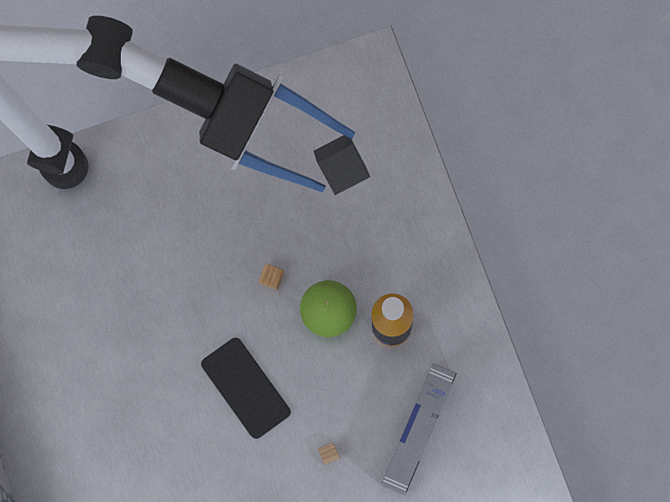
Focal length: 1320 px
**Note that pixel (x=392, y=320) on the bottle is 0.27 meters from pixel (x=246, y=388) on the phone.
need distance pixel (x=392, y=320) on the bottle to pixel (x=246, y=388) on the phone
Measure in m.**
Straight line: 0.27 meters.

